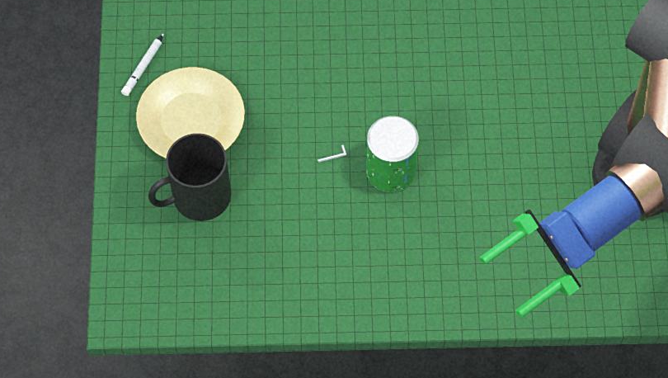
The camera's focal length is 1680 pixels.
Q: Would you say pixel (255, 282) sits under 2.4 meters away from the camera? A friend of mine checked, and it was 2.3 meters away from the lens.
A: Yes.
